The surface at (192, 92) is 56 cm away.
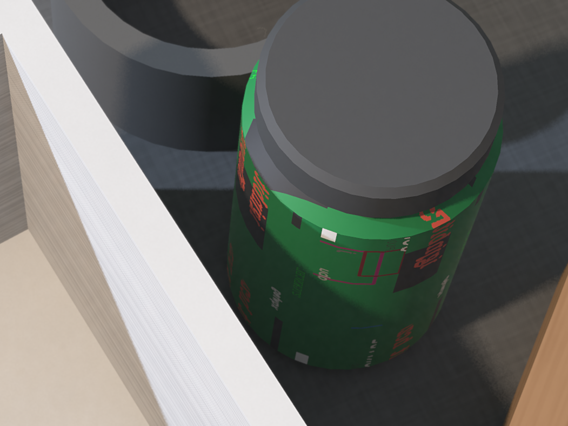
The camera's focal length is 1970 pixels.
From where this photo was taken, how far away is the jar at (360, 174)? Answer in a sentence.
The range from the camera to the jar at (360, 174) is 46.1 cm.
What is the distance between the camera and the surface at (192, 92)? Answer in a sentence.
Along the camera's viewing axis, the surface at (192, 92) is 56 cm out.
